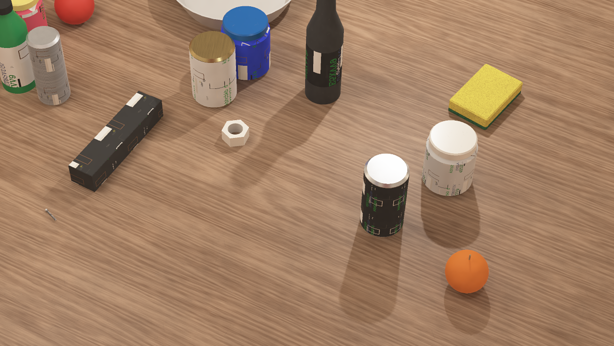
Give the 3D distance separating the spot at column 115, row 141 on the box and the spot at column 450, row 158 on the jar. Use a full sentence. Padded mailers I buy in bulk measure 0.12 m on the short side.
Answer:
The straight-line distance between the spot at column 115, row 141 on the box and the spot at column 450, row 158 on the jar is 0.52 m.
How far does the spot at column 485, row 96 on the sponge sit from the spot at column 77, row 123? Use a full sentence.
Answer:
The Euclidean distance from the spot at column 485, row 96 on the sponge to the spot at column 77, row 123 measures 0.67 m.
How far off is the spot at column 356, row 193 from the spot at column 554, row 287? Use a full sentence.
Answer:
Between the spot at column 554, row 287 and the spot at column 356, row 193, the distance is 0.33 m.
